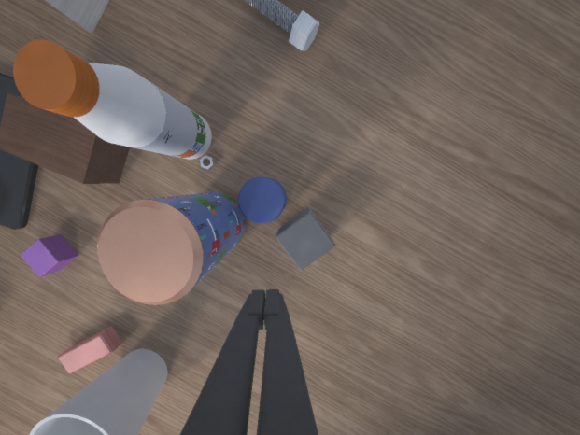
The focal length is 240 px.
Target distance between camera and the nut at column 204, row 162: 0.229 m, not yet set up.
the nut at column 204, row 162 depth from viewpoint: 0.248 m
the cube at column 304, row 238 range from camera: 0.217 m
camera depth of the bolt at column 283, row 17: 0.211 m
